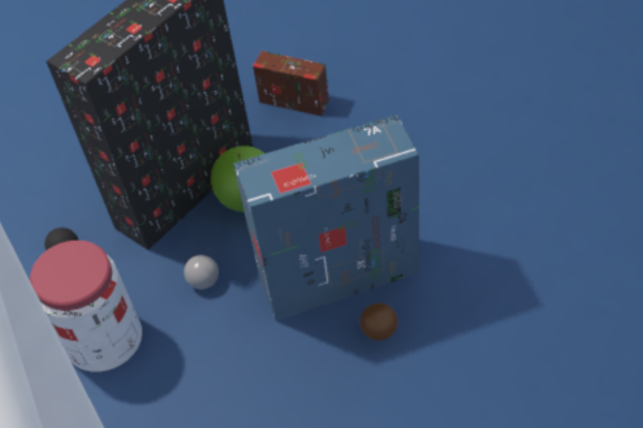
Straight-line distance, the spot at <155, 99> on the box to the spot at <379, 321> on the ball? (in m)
0.344
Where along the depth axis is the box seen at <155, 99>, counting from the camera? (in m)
1.096
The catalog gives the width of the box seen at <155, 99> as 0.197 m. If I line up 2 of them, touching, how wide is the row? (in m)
0.394
